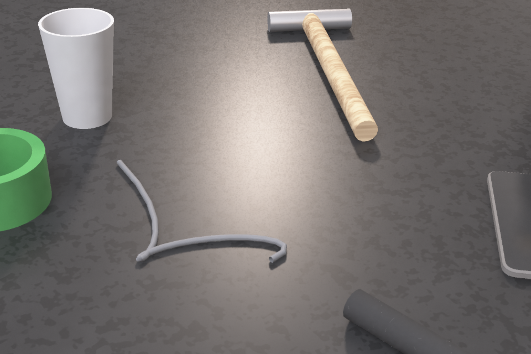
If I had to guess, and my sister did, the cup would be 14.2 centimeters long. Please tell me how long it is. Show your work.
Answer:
Depth ≈ 83.5 cm
Edge pixels: (76, 8), (76, 128)
Span in the image = 128 - 8 = 120 px
Focal length ≈ 800 px
Actual span = depth * span in the image / focal length = 83.5 * 120 / 800 = 12.5 cm
